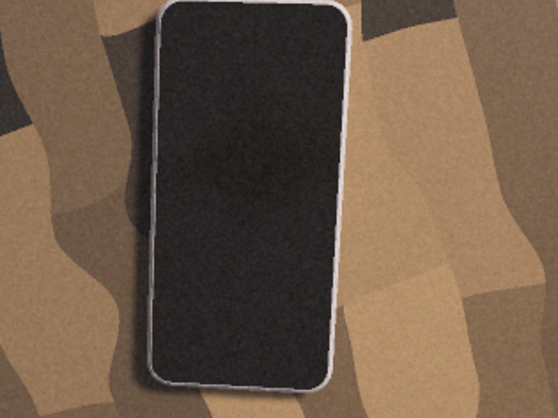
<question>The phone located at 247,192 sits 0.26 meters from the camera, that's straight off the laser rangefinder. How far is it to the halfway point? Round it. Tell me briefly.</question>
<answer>That would be 0.13 meters.</answer>
